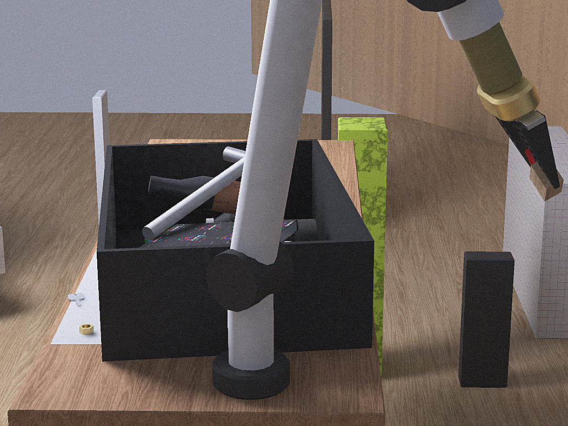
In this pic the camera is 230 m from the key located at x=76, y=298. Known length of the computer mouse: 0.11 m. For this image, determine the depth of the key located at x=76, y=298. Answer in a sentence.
That 230 m doesn't fit this picture. I'd estimate 2 m.
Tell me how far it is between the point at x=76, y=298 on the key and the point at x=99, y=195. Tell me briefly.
Approximately 2.61 m.
